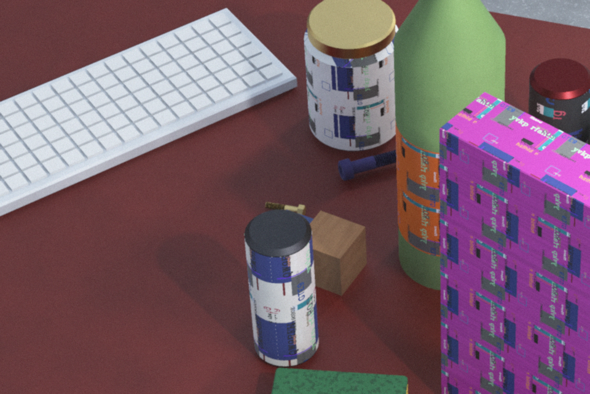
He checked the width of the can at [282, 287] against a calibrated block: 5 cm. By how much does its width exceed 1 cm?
4 cm
